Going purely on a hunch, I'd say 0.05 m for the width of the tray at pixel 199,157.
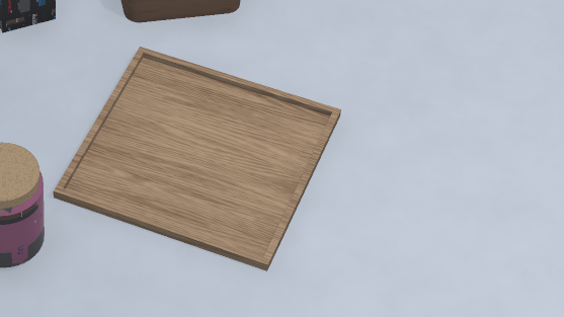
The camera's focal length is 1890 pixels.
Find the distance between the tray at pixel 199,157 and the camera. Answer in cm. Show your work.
Real size ≈ 23.3 cm
Endpoints: (96, 119), (304, 190)
Apparent size = √((304 − 96)² + (190 − 119)²) = 220 px
Distance = focal length × real size ÷ apparent size = 1890 × 23.3 ÷ 220 = 200.2 cm
